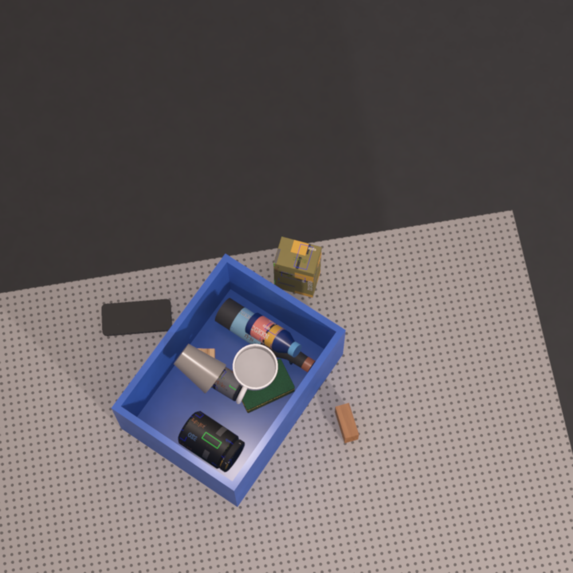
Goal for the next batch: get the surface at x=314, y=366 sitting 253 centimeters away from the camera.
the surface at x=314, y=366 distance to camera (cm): 279
